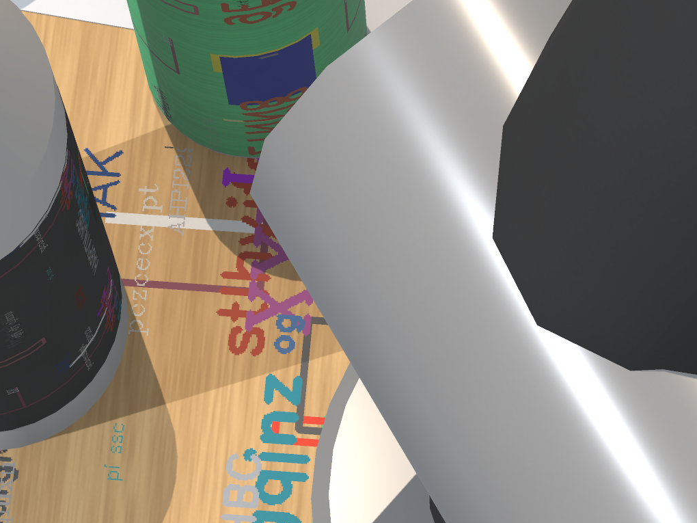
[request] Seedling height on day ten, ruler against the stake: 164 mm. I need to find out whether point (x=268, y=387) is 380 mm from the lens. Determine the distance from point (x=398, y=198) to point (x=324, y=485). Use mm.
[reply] Somewhere around 171 mm.
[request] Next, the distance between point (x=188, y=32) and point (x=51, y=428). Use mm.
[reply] It comes to 104 mm.
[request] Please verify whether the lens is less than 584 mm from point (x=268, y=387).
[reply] no
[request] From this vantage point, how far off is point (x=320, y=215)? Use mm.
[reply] 531 mm from the camera.
